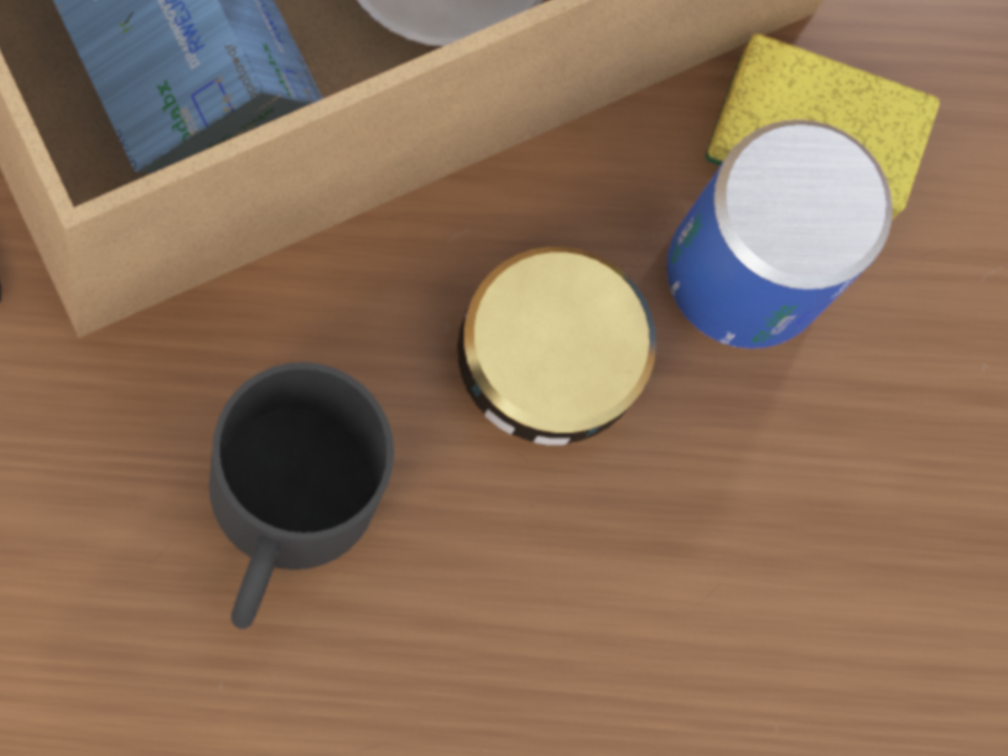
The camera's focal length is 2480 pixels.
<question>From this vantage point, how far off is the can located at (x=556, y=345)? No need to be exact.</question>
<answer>109 centimeters.</answer>
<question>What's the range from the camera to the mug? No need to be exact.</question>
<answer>111 centimeters.</answer>
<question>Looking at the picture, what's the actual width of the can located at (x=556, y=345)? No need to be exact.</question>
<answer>8 centimeters.</answer>
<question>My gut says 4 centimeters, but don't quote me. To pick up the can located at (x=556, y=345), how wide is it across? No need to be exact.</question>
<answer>8 centimeters.</answer>
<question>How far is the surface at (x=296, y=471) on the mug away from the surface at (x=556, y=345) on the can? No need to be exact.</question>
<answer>13 centimeters.</answer>
